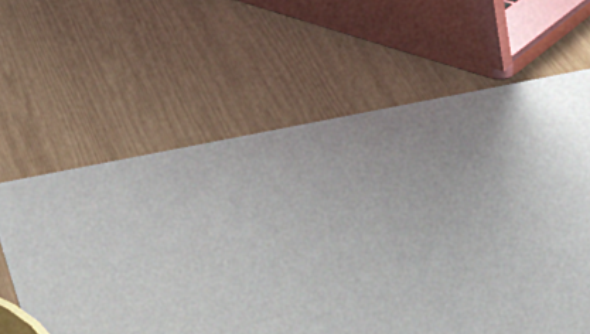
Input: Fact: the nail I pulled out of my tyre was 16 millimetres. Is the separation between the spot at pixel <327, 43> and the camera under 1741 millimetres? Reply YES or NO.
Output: YES
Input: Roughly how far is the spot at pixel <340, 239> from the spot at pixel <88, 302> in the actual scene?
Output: Looks like 115 millimetres.
